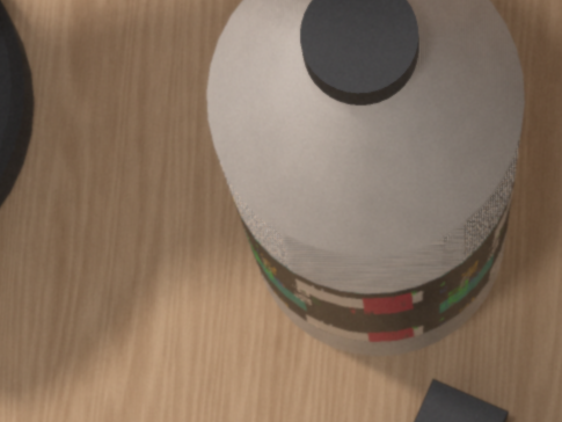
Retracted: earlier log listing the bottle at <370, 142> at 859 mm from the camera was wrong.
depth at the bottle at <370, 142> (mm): 839
